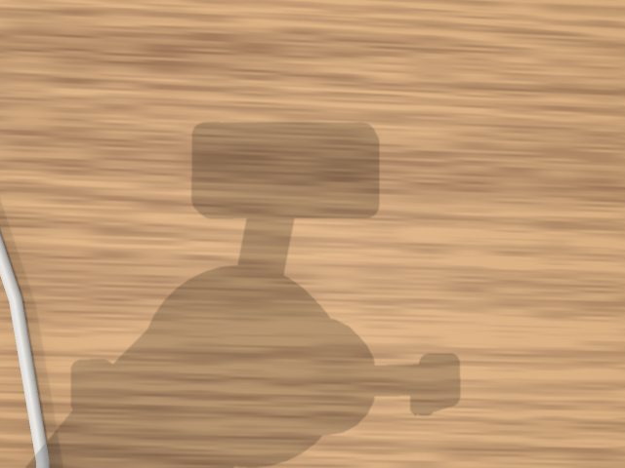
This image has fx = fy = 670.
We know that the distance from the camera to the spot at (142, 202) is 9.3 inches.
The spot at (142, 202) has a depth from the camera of 9.3 inches.
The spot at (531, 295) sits 9.4 inches from the camera.
